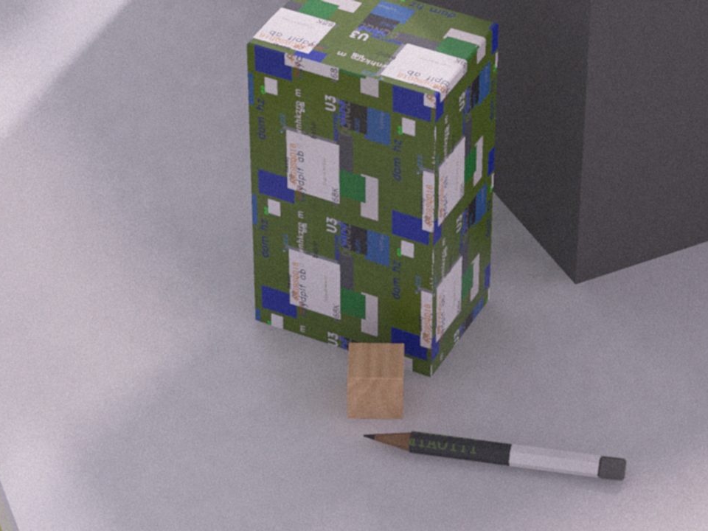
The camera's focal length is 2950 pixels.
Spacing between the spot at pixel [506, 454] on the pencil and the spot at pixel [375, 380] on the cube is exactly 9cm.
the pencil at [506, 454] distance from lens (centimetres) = 173
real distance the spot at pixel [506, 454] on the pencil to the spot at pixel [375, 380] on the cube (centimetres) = 9
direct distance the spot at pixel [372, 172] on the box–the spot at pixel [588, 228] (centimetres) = 19
